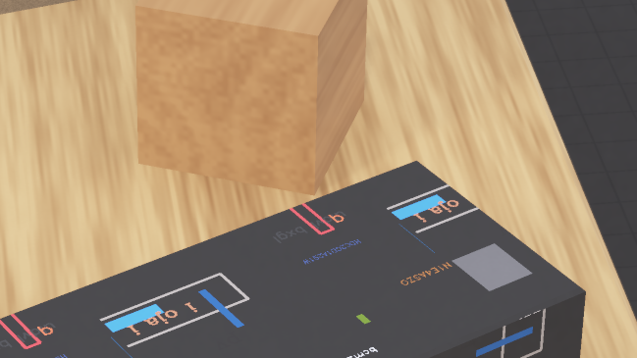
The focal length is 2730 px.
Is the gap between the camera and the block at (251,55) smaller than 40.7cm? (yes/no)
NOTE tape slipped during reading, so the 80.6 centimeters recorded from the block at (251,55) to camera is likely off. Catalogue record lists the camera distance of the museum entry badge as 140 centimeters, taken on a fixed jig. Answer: no
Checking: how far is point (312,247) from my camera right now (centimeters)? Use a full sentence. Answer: The camera sees point (312,247) at a depth of 51.2cm.
